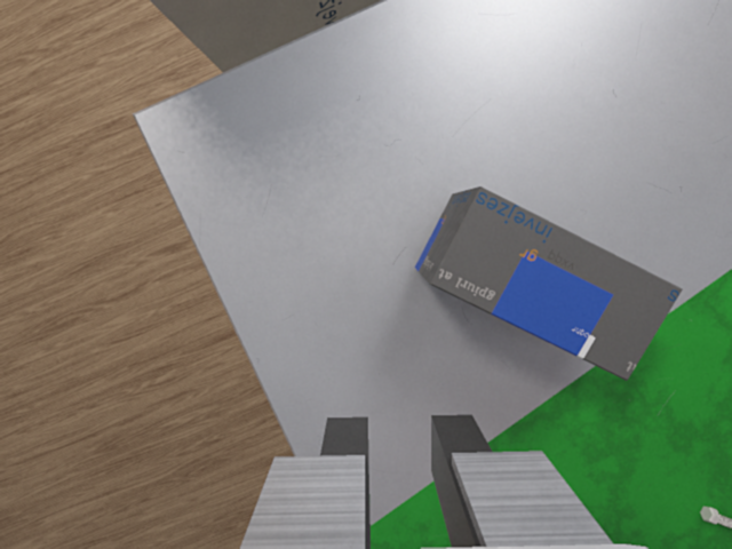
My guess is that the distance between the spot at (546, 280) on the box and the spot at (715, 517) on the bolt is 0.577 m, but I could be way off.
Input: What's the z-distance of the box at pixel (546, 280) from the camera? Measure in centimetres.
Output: The camera sees the box at pixel (546, 280) at a depth of 17.6 cm.
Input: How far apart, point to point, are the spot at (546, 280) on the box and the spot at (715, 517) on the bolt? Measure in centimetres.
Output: Measured point to point, the spot at (546, 280) on the box and the spot at (715, 517) on the bolt are 20.8 cm apart.
